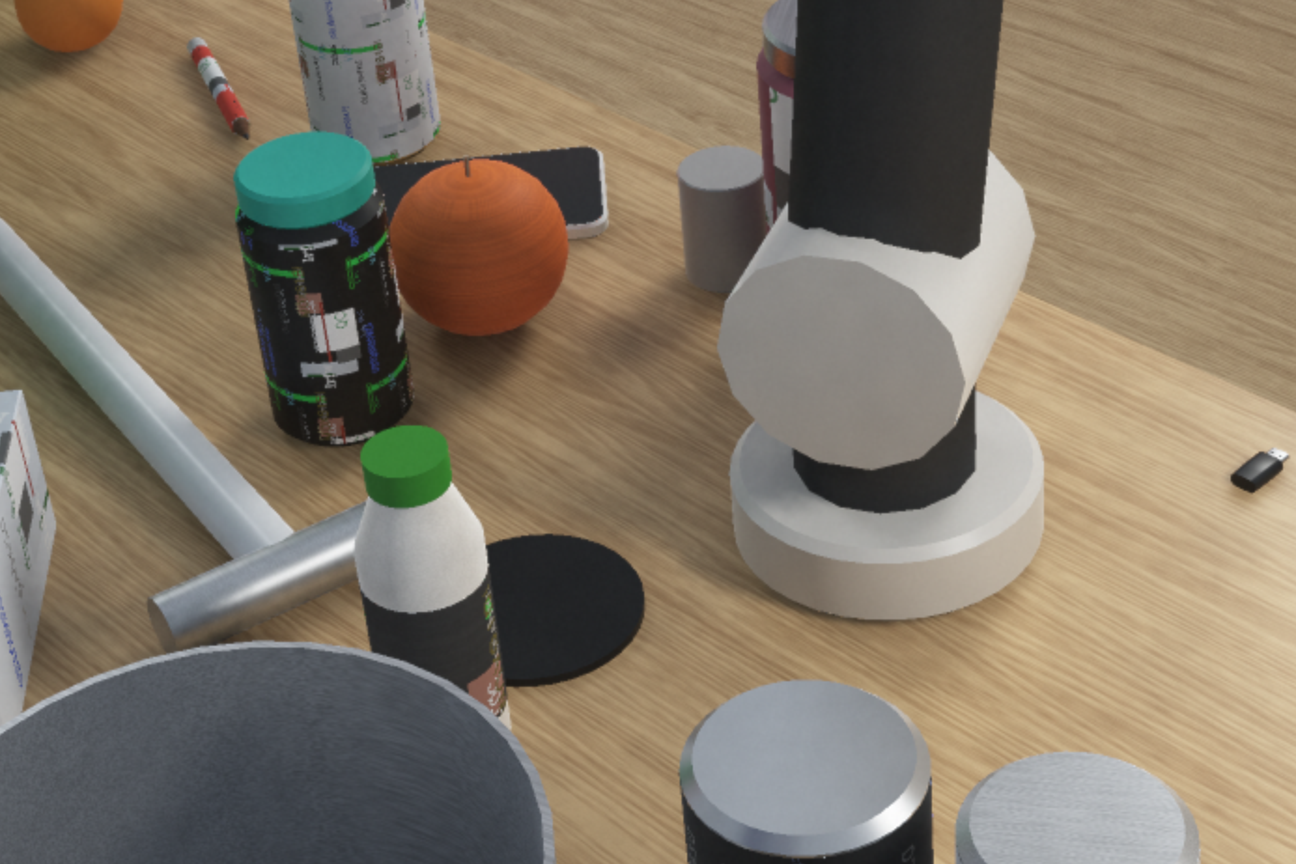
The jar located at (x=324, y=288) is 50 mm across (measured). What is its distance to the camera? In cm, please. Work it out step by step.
Physical size ≈ 5.0 cm, as given
Edge pixels: (251, 300), (395, 278)
Size in pixels = √((395 − 251)² + (300 − 278)²) = 146 px
Focal length ≈ 2590 px
Depth = focal length × physical size / size in pixels = 2590 × 5.0 / 146 = 88.7 cm
